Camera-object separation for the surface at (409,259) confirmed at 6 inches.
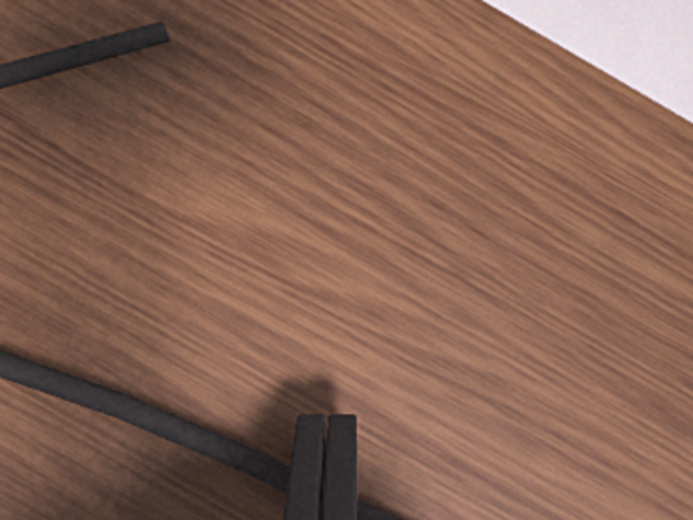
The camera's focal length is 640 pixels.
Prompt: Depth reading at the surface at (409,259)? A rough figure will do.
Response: It's 6 inches away.

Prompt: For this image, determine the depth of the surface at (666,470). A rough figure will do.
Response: 6 inches.

